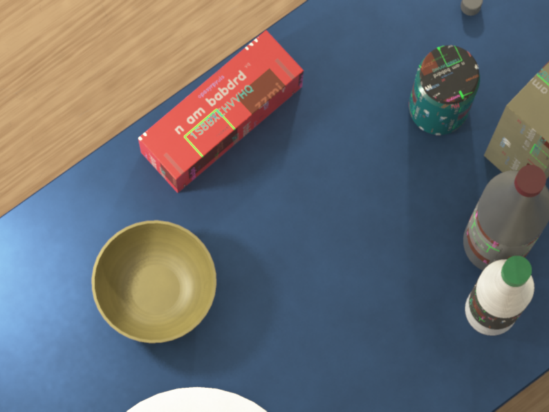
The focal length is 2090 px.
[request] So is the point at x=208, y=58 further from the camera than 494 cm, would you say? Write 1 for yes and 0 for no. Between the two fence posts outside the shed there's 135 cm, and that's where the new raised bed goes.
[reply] 0
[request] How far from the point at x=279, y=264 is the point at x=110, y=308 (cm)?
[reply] 20
